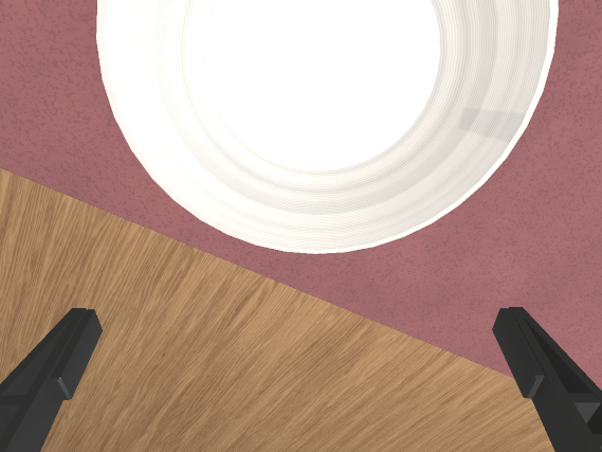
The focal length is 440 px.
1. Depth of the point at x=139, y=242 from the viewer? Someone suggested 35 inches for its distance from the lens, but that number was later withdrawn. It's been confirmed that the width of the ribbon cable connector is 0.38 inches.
~48.3 inches
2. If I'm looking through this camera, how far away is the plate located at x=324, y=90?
~8 inches
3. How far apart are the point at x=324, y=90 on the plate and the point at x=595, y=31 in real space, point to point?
~4.8 inches
